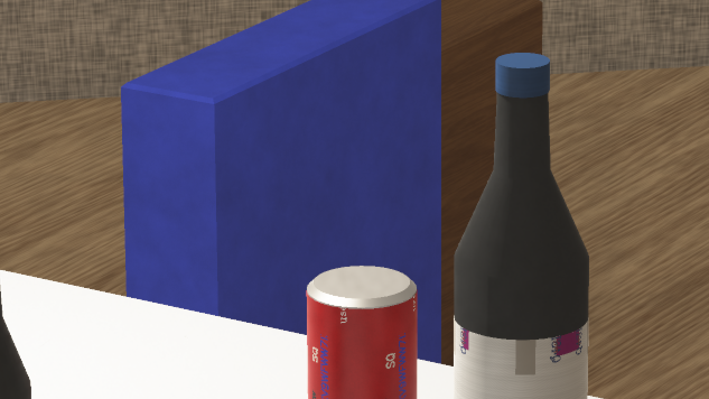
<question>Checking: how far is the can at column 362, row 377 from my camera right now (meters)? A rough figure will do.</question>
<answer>Roughly 2.5m.</answer>
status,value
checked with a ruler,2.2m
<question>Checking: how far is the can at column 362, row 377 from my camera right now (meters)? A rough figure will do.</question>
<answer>It's 2.2m away.</answer>
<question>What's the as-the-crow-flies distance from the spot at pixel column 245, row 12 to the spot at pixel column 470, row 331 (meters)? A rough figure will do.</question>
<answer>3.2m</answer>
